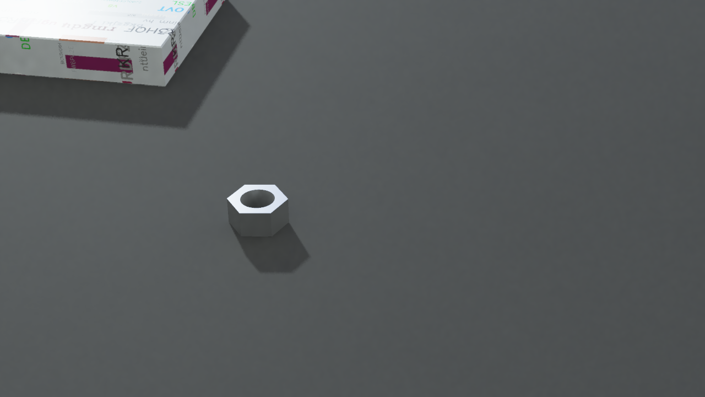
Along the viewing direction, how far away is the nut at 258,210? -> About 59.3 cm.
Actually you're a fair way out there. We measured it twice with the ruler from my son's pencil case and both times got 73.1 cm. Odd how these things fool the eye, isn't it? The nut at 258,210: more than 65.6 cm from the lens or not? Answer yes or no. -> Yes
